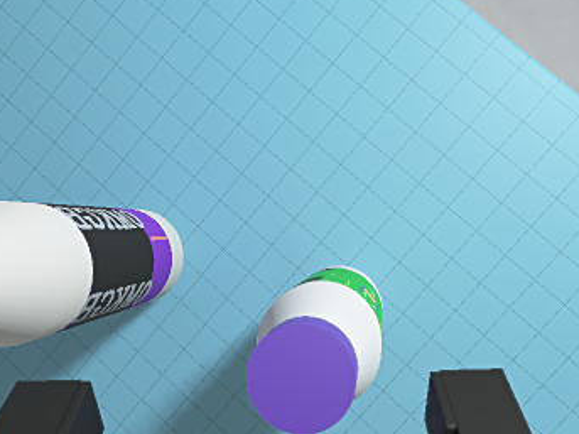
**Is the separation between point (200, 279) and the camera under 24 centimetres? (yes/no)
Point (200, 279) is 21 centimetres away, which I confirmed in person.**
Yes

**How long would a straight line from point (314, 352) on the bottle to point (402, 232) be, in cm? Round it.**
Roughly 10 centimetres

